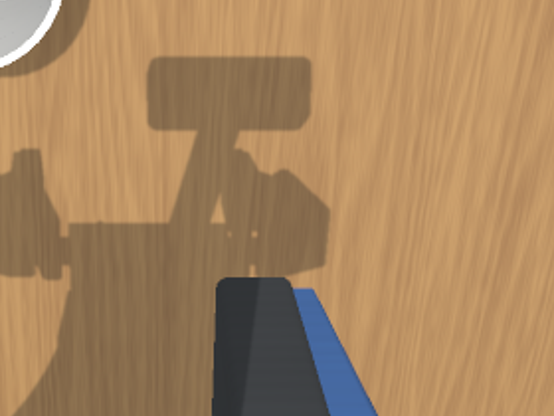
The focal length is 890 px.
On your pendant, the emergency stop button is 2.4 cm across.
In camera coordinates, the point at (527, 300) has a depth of 48.5 cm.
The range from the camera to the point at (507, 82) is 43.8 cm.
